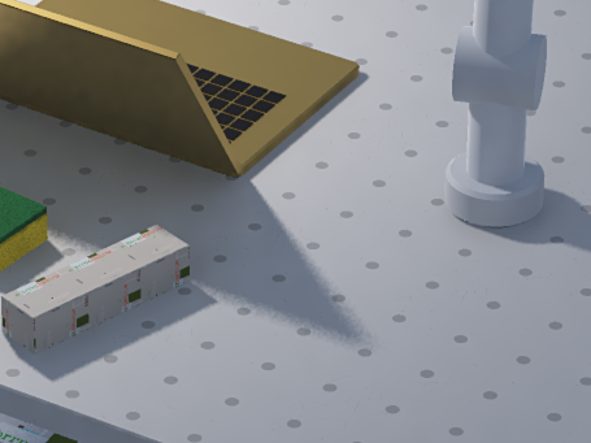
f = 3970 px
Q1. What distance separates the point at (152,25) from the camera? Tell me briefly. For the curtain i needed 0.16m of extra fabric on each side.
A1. About 3.76m.

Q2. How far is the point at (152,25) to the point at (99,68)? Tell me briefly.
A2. Straight line: 0.28m.

